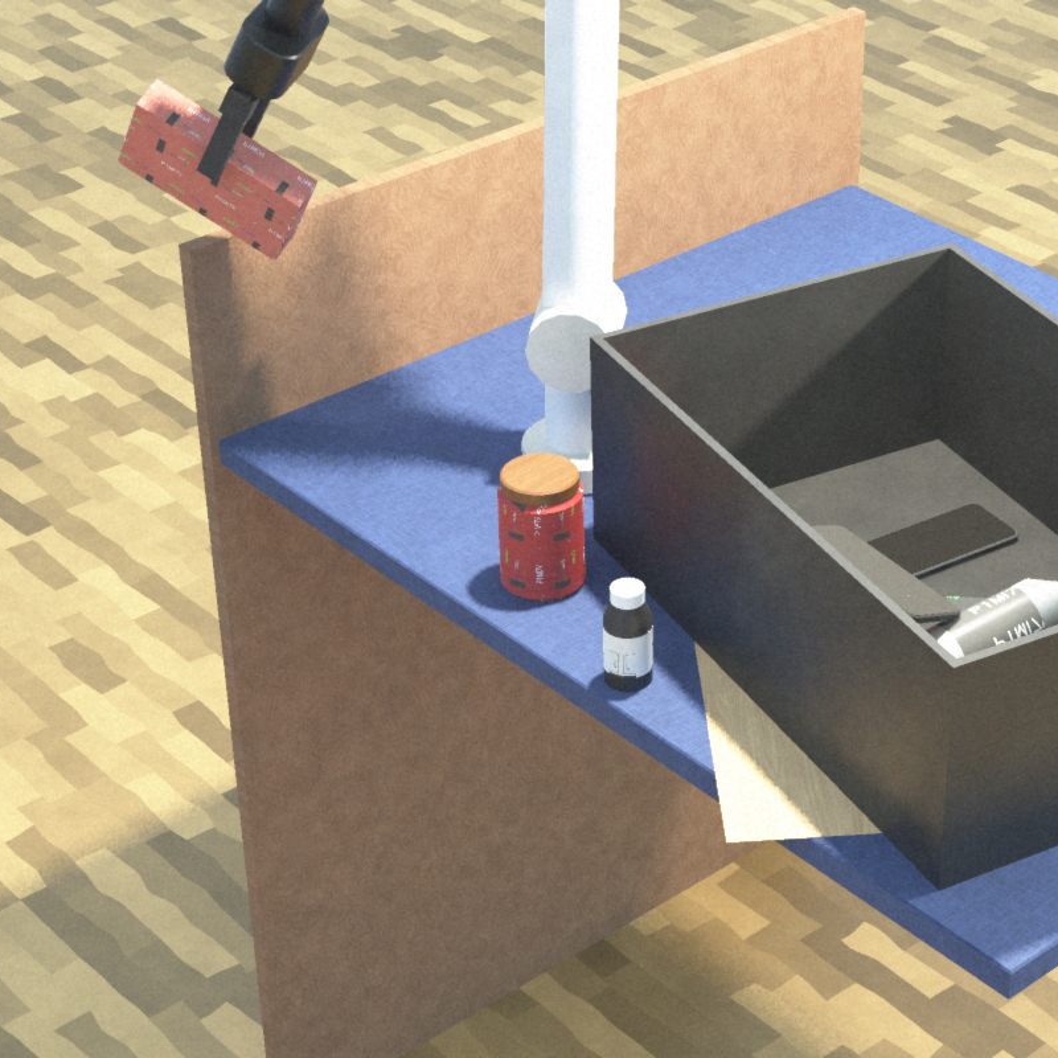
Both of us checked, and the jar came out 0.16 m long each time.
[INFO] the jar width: 0.09 m.
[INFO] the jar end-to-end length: 0.16 m.
